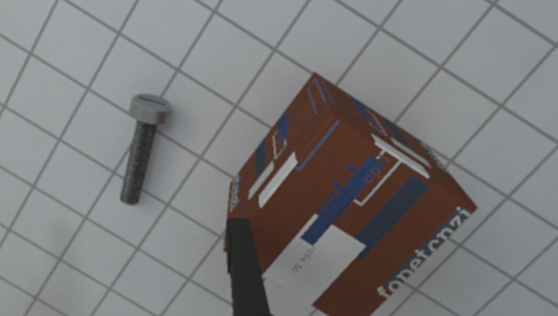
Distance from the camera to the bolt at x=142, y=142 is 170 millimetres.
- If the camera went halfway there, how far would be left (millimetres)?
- That comes to 85 millimetres.
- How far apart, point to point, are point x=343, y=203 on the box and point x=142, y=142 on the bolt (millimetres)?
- Going straight from point x=343, y=203 on the box to point x=142, y=142 on the bolt covers 72 millimetres.
